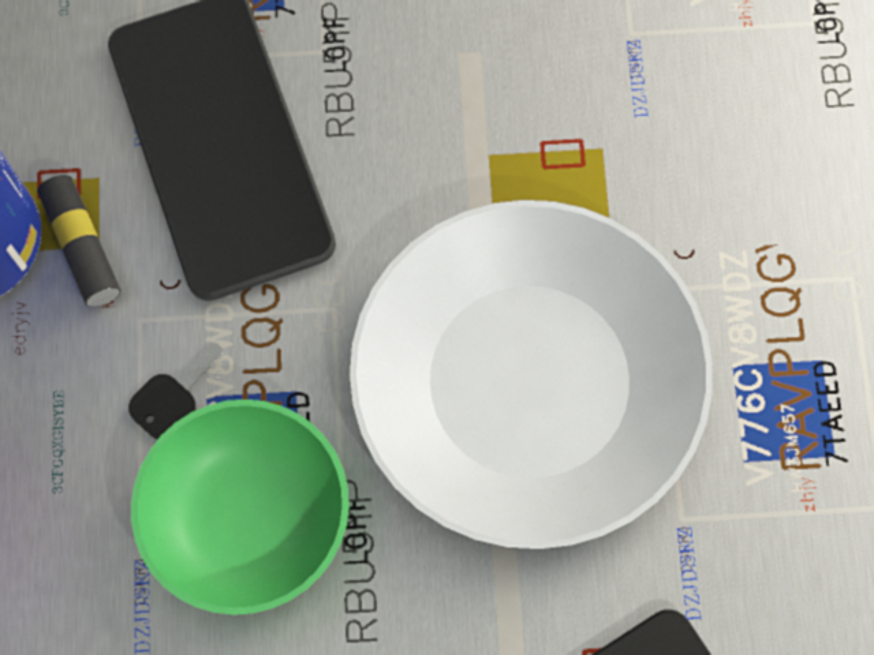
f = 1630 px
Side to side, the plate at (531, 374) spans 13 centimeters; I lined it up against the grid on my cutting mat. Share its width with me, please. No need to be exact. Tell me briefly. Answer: 13 centimeters wide.
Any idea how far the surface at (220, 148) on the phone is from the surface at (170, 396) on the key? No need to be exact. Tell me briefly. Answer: 10 centimeters
